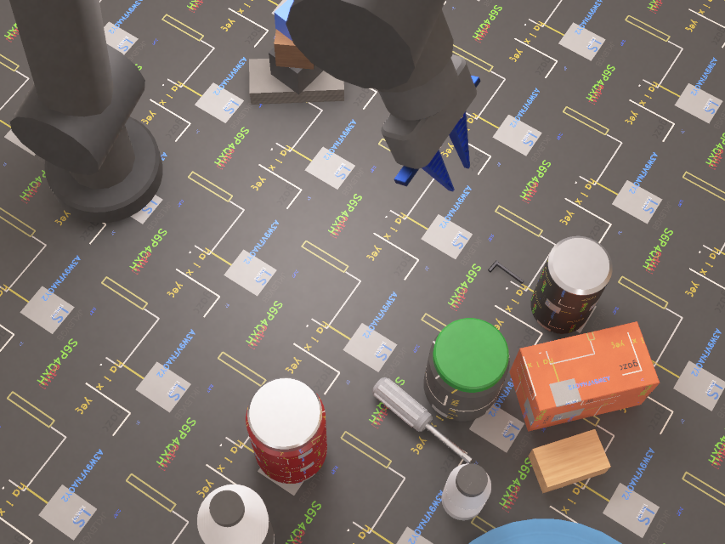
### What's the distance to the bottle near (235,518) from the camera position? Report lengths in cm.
Somewhere near 95.5 cm.

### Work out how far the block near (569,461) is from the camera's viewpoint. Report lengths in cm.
113.6 cm, roughly.

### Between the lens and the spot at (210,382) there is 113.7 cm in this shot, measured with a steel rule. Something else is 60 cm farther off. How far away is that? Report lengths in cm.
Going by the figure you gave, it's 173.7 cm.

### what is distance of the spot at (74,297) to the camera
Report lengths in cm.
That's 117.2 cm.

